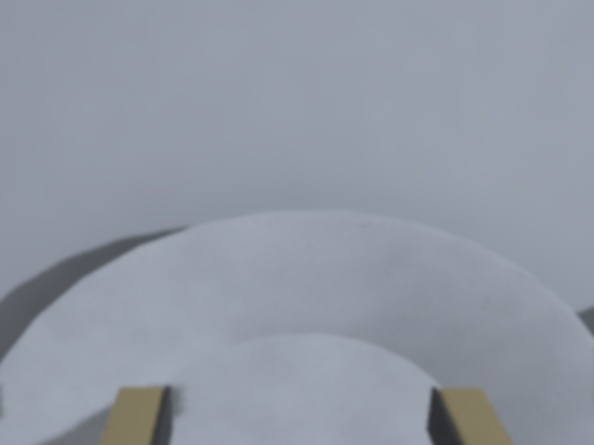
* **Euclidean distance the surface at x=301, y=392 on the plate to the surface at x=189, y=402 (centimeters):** 4
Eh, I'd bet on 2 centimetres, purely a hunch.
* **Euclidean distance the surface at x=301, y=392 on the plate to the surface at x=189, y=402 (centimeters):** 4
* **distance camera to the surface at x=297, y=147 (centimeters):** 16
